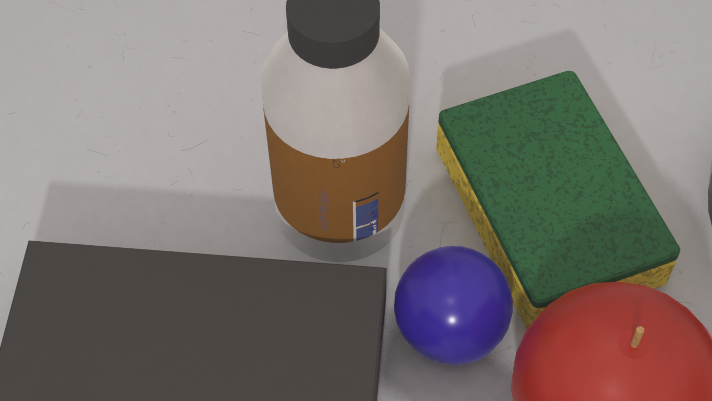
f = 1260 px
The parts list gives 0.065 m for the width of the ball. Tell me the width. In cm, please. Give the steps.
Actual size = 6.5 cm (as stated)
There's nothing to calculate: the width is 6.5 cm.
